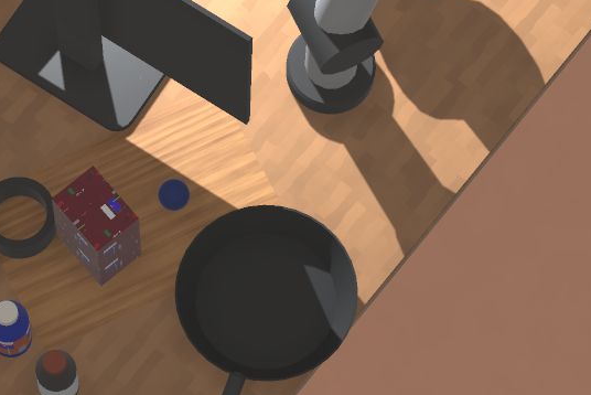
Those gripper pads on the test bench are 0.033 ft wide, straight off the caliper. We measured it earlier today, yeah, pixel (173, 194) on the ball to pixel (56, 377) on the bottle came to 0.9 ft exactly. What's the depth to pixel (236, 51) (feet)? 12.2 ft from the camera.
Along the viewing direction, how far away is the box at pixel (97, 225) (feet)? 12.5 ft.
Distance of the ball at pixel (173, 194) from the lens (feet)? It's 12.9 ft away.
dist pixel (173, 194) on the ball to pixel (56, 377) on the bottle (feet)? It's 0.9 ft.
